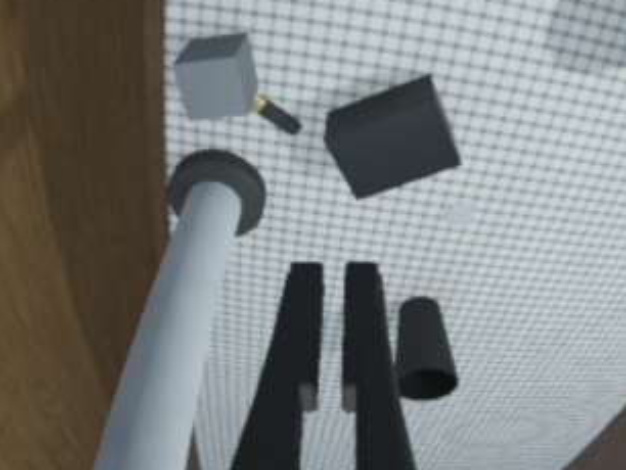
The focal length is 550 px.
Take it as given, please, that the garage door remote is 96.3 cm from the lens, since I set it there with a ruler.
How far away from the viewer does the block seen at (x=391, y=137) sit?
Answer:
39.8 cm
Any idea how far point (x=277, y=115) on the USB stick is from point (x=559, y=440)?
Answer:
72.7 cm
